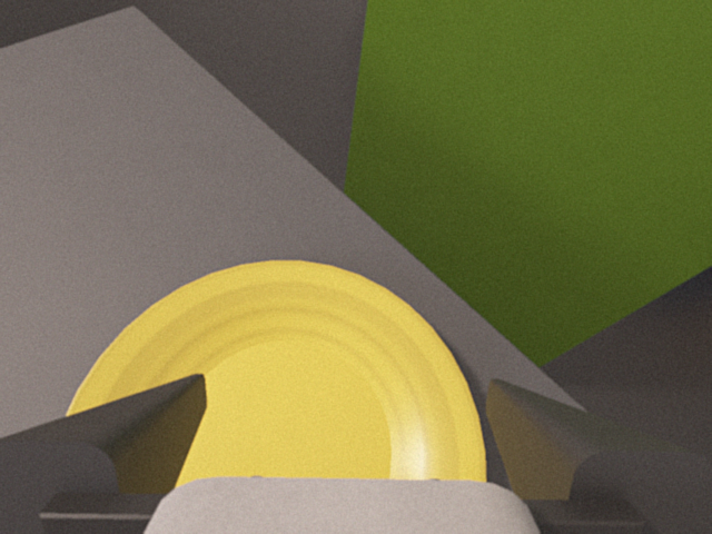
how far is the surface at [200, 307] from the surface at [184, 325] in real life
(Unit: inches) 0.5 in
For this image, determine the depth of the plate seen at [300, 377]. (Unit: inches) 9.7 in
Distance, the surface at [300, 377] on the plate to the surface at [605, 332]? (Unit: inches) 43.2 in
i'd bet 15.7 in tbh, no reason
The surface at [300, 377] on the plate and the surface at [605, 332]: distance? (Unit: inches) 43.2 in
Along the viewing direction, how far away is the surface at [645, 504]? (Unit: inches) 3.5 in
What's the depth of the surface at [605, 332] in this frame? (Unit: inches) 43.1 in
